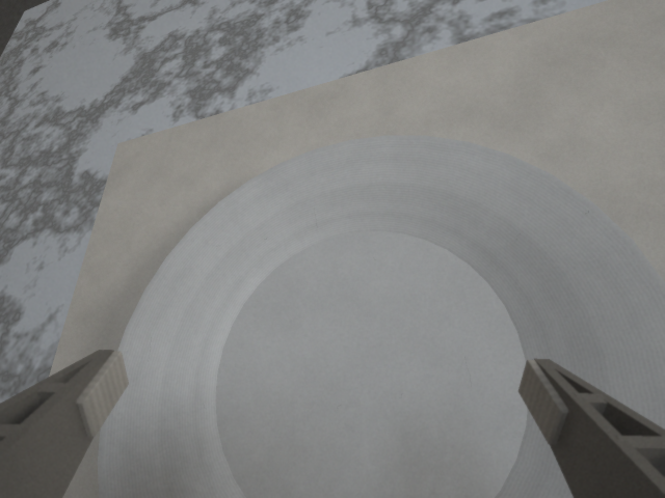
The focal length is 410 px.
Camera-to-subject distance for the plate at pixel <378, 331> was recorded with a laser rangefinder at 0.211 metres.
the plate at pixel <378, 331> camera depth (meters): 0.211
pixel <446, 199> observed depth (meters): 0.227
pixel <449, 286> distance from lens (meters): 0.211
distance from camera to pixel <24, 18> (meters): 0.596
